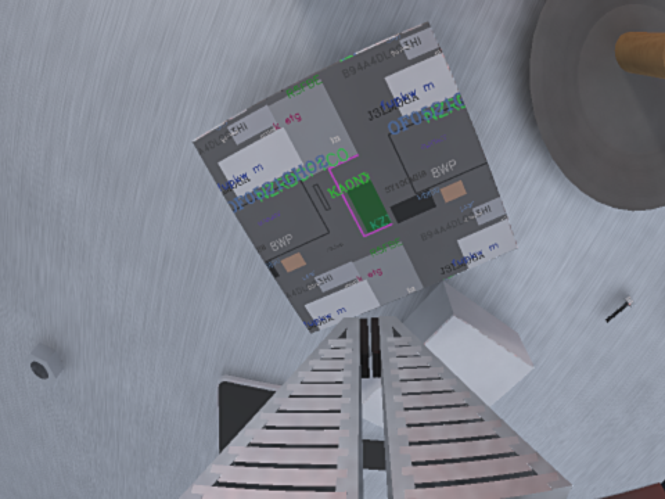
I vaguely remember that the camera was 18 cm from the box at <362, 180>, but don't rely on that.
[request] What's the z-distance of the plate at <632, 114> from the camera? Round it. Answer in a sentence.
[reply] The camera is separated from the plate at <632, 114> by 26 cm.
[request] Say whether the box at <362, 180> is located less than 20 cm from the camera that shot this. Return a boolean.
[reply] false
